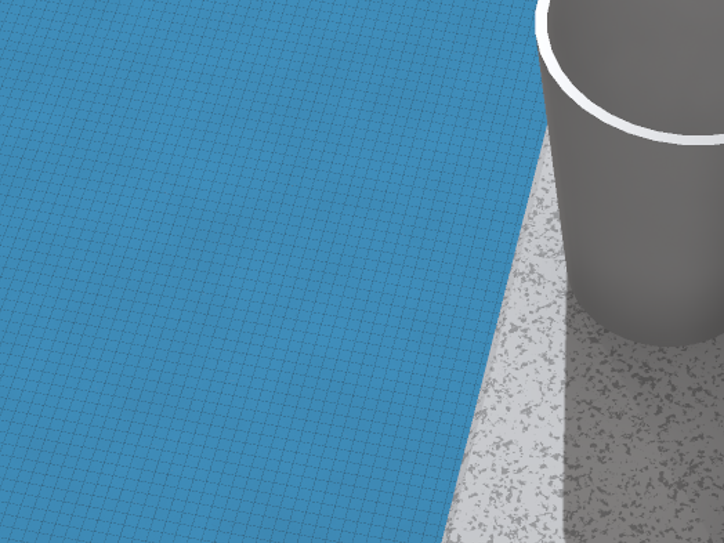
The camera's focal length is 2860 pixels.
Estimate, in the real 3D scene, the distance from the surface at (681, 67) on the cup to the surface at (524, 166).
I get 1219 mm.
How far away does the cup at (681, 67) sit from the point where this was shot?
Maybe 769 mm.
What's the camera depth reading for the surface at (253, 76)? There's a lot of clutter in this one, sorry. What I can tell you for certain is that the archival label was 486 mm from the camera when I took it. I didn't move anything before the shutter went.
Around 2041 mm.
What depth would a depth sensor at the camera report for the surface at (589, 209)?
The camera is 733 mm from the surface at (589, 209).
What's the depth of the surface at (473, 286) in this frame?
Maybe 1926 mm.
